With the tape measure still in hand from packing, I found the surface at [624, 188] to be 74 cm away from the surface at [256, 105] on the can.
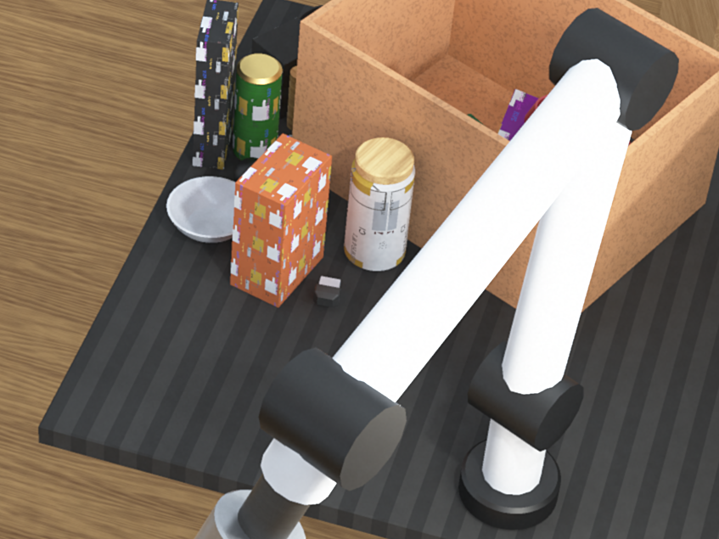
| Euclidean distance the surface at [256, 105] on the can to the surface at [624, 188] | 74 cm. |
